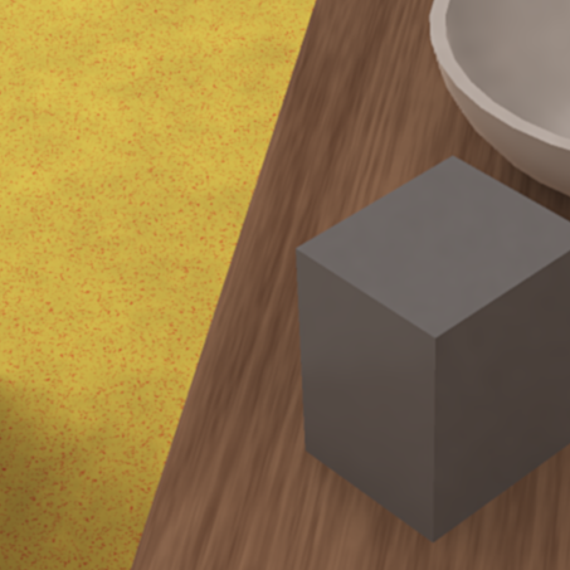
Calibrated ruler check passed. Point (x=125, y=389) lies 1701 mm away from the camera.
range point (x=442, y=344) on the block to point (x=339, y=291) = 27 mm
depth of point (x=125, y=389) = 1701 mm
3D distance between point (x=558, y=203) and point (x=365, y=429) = 116 mm
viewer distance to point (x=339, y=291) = 403 mm
